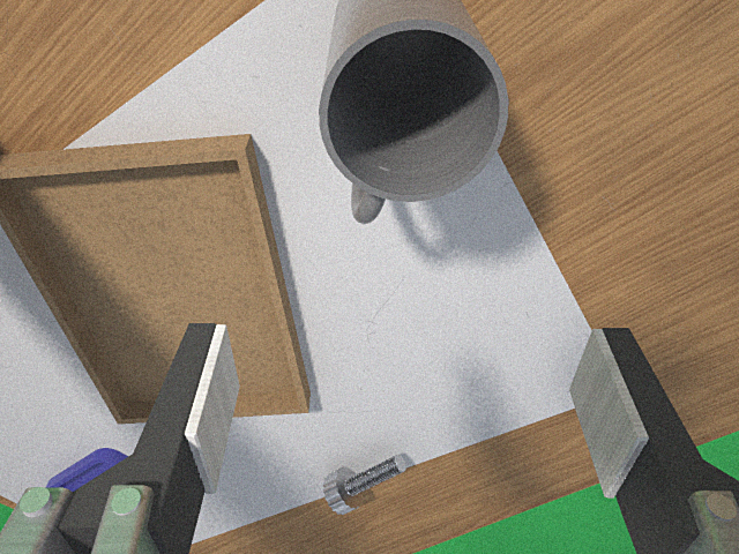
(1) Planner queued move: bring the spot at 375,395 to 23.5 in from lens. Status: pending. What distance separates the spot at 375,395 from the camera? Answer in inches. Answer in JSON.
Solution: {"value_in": 18.3}
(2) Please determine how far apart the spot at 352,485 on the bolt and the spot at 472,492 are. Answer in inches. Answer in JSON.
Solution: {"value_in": 5.2}
